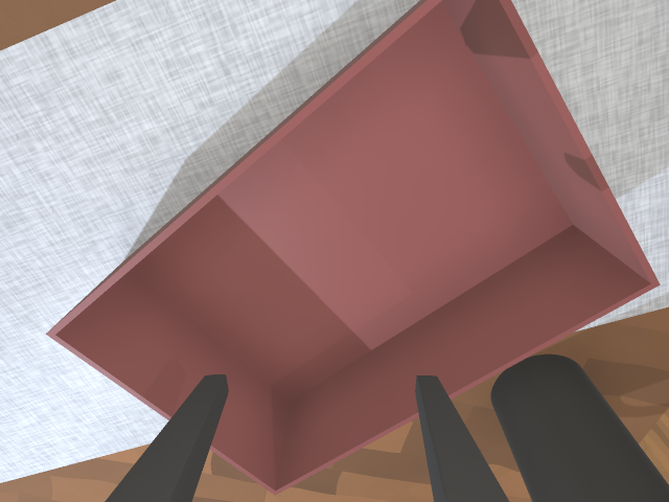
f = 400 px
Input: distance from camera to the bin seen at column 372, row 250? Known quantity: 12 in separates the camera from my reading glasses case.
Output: ~9.5 in
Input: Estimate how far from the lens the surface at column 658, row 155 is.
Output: ~8.4 in
